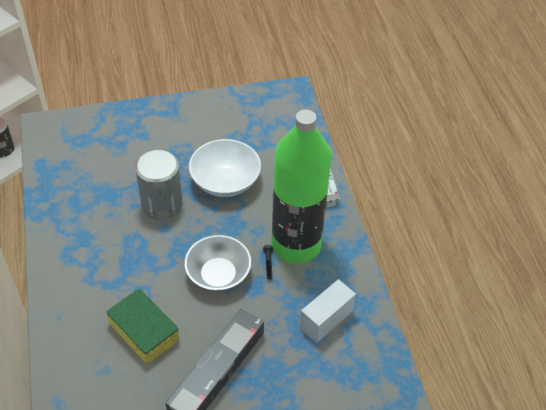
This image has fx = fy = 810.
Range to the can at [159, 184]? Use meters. 1.37 metres
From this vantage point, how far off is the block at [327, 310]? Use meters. 1.28 metres
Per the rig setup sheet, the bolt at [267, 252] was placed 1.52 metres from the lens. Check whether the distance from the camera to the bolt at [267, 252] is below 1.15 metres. no
